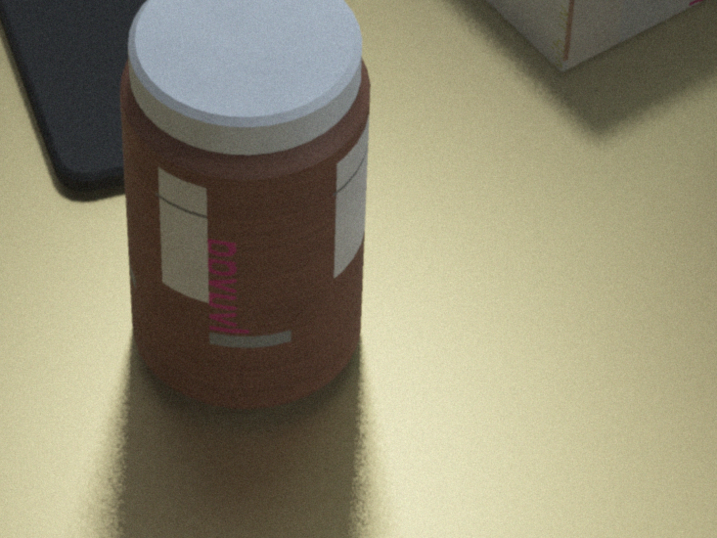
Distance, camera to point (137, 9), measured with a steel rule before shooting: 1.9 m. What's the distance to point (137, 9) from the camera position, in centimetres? 190 centimetres.
